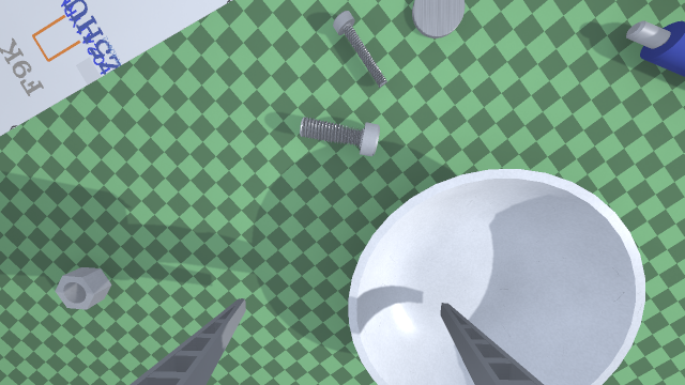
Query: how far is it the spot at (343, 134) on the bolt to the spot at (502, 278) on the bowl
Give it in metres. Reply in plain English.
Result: roughly 0.091 m
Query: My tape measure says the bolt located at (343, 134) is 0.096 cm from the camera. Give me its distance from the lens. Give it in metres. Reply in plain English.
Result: 0.096 cm can't be right. It looks like about 0.096 m.
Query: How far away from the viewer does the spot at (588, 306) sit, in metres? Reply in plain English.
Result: 0.095 m.
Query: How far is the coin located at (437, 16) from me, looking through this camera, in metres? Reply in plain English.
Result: I'd estimate 0.093 m.
